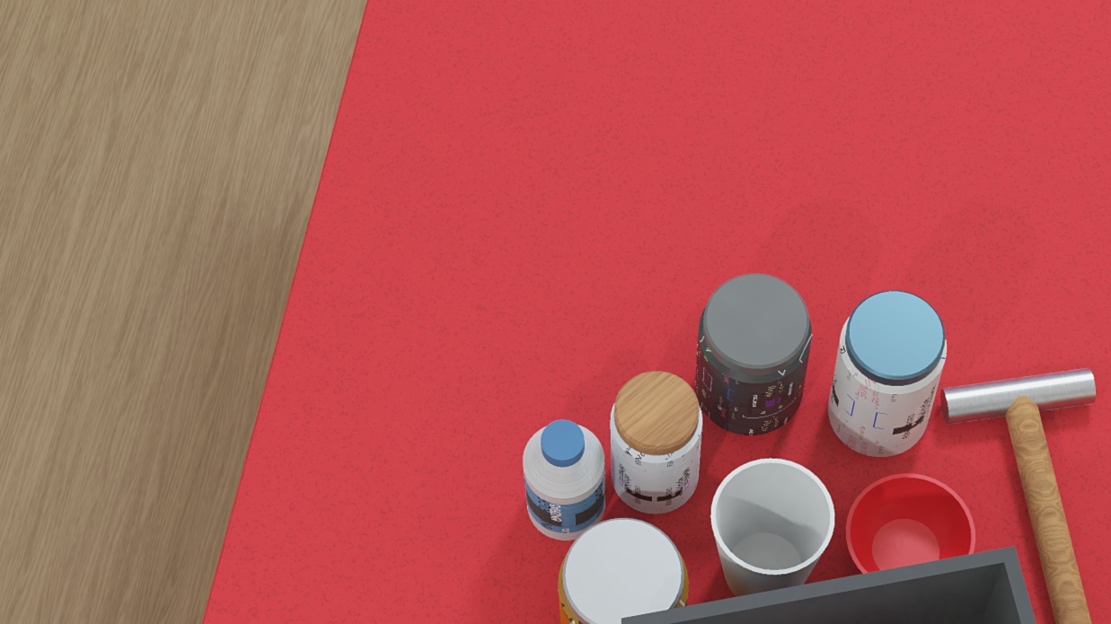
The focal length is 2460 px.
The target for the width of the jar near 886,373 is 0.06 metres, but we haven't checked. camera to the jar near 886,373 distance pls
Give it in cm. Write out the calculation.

True size ≈ 7.2 cm
Endpoints: (835, 364), (937, 382)
Size in the image = √((937 − 835)² + (382 − 364)²) = 104 px
Distance from the camera = focal length × true size ÷ size in the image = 2460 × 7.2 ÷ 104 = 170.3 cm
